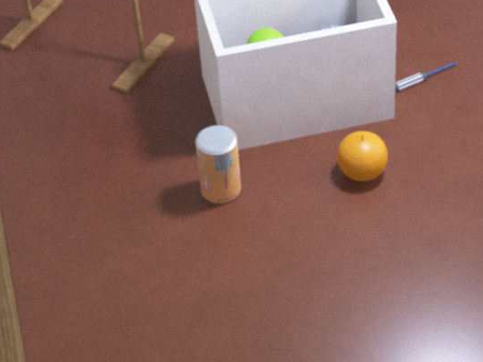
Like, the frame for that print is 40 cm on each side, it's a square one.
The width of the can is 6 cm.
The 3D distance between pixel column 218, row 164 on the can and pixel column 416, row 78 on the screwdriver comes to 44 cm.
